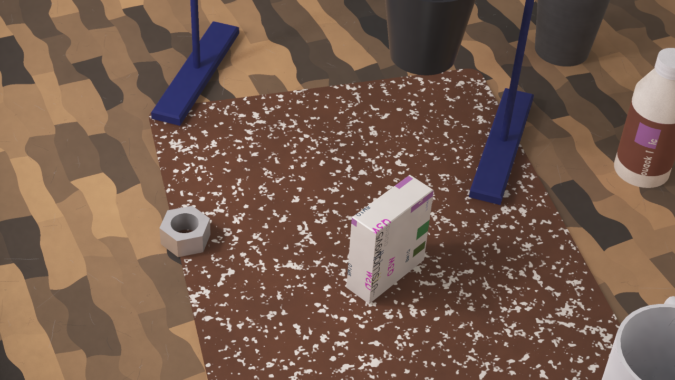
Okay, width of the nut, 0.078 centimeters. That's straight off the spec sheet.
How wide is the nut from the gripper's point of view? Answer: About 4.3 centimeters, going by the photo. Is 0.078 centimeters a typo?
